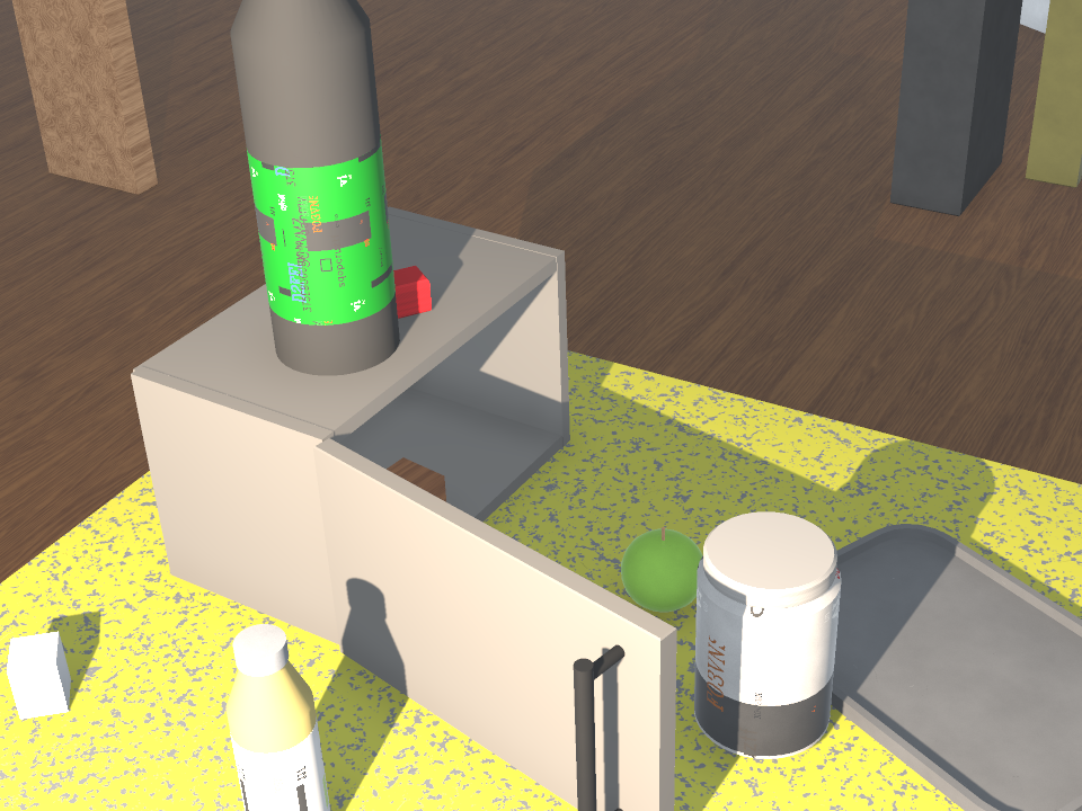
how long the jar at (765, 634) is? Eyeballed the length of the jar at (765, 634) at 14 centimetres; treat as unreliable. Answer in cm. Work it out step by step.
Depth ≈ 101.4 cm
Edges: (754, 757), (774, 513)
Size in the image = √((774 − 754)² + (757 − 513)²) = 245 px
Focal length ≈ 1610 px
Actual size = depth × size in the image / focal length = 101.4 × 245 / 1610 = 15.4 cm
